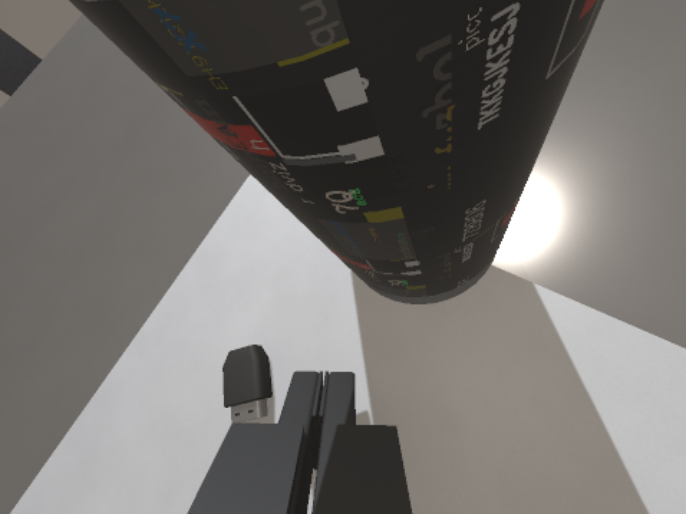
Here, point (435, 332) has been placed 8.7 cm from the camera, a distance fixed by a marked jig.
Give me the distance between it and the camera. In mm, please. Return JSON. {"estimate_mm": 87}
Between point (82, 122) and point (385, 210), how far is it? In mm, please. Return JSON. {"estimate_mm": 285}
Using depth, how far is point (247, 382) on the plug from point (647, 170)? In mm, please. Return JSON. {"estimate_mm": 137}
